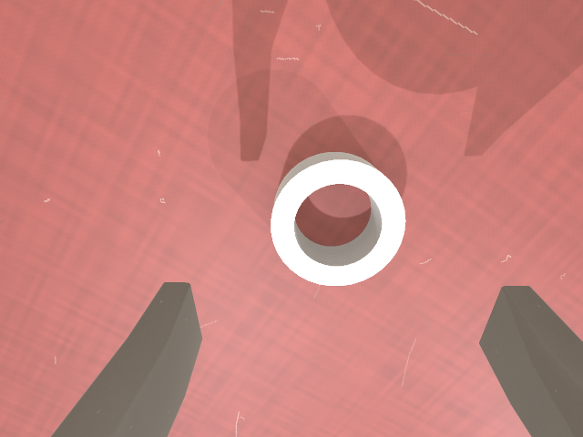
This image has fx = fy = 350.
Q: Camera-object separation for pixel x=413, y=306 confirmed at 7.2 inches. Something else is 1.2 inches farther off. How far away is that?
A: 8.4 inches
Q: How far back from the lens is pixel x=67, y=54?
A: 5.7 inches
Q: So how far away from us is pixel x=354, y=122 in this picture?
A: 6 inches
